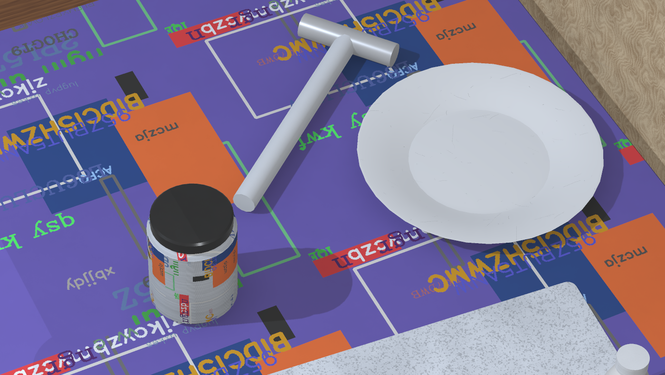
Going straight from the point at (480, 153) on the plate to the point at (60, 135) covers 0.44m.
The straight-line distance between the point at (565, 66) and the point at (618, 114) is 0.08m.
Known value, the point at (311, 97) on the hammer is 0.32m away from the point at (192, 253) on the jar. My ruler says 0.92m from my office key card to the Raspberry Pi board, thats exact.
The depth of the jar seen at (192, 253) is 2.17m.
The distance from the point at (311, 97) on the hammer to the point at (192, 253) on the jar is 0.32m.
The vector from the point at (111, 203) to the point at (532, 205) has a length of 0.43m.
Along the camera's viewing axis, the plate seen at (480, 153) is 2.41m out.
